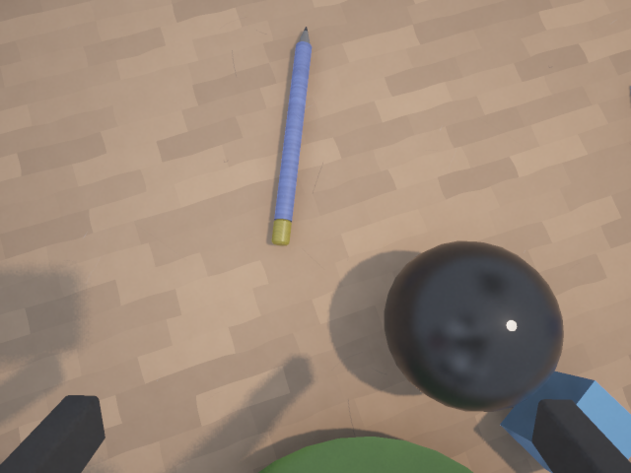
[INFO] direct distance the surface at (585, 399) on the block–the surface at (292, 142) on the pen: 16.9 cm.
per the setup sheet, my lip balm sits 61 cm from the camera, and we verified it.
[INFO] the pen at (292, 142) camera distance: 19.6 cm.
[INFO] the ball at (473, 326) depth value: 12.8 cm.
